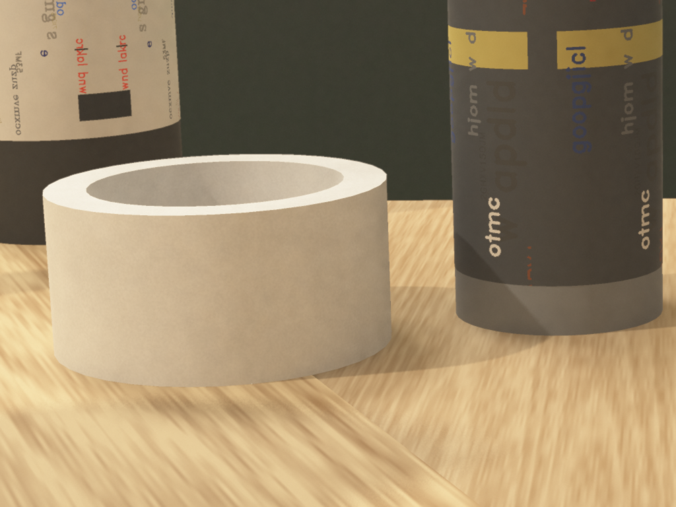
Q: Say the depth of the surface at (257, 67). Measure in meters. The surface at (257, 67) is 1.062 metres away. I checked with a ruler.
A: 1.062 metres.
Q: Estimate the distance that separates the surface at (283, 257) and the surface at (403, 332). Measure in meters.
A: 0.068 metres.
